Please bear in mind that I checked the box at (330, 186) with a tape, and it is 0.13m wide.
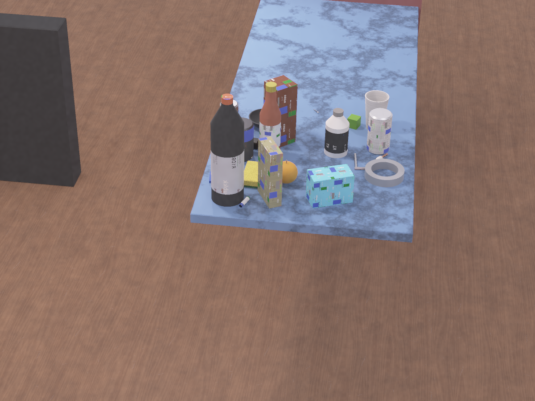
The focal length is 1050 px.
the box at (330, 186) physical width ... 0.13m
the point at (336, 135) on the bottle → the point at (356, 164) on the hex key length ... 0.1m
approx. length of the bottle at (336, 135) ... 0.15m
